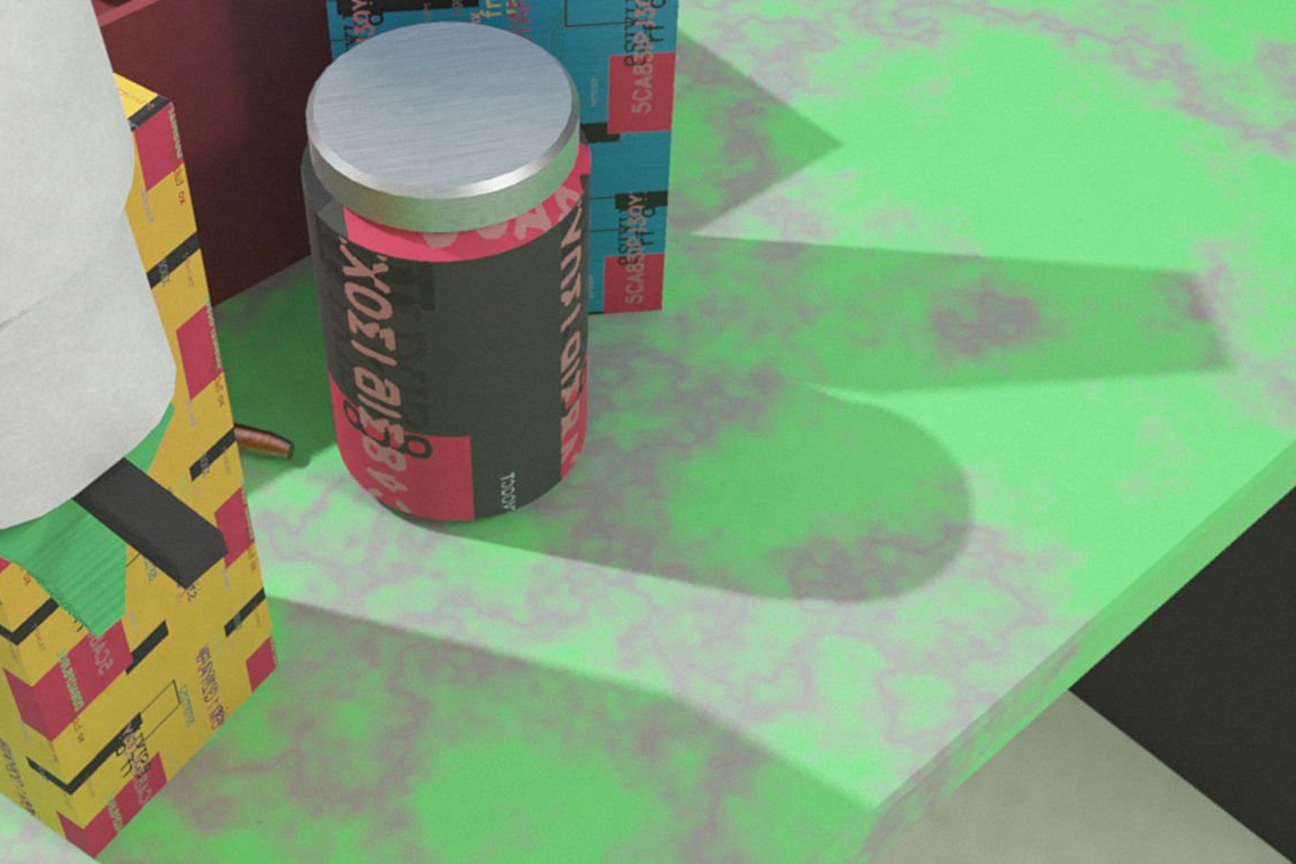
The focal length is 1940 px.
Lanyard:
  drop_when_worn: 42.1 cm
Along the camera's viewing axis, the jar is 48.5 cm out.
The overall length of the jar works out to 14 cm.
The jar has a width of 7.3 cm.
